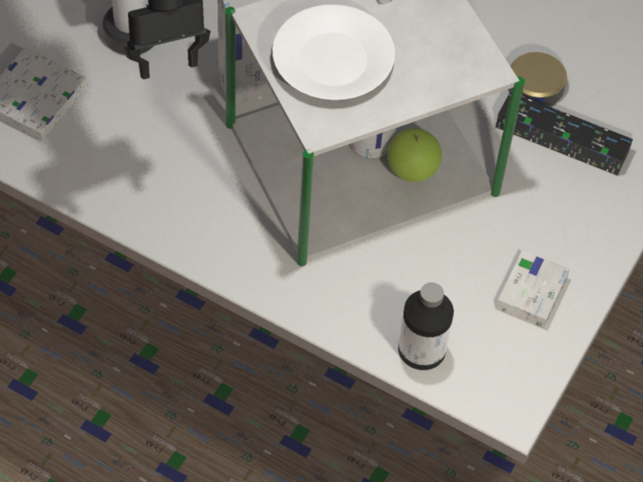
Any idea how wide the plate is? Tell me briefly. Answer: Close to 0.16 m.
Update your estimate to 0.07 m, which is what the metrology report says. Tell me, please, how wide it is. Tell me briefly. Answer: I'll go with the given 0.07 m.
